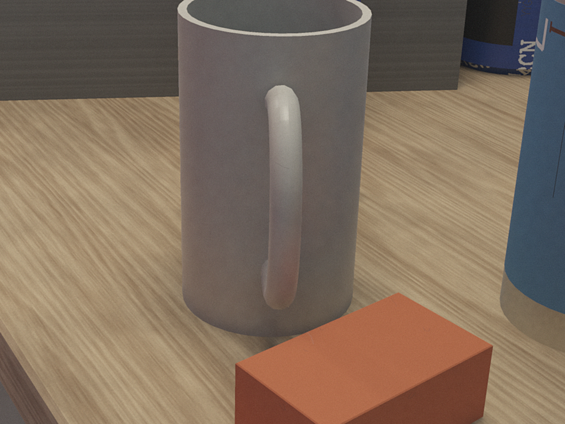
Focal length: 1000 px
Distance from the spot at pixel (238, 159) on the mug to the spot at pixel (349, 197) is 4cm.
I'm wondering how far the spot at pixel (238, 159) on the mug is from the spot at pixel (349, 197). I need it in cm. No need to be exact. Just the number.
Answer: 4
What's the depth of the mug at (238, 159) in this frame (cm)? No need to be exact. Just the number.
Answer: 29
